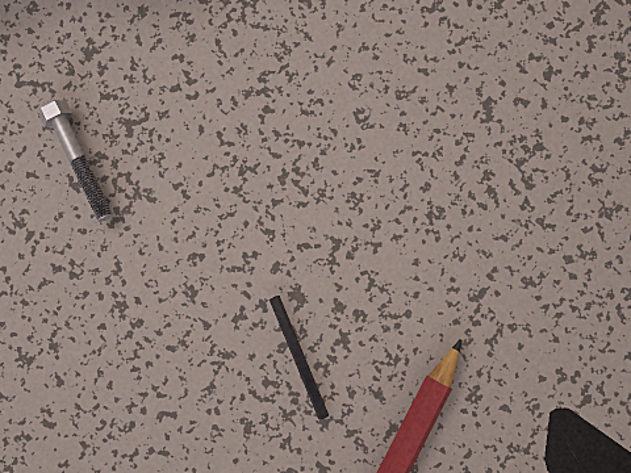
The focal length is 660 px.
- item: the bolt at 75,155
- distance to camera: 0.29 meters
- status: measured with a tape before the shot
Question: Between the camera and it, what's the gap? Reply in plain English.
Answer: The distance from the camera to the bolt at 75,155 is 0.29 meters.

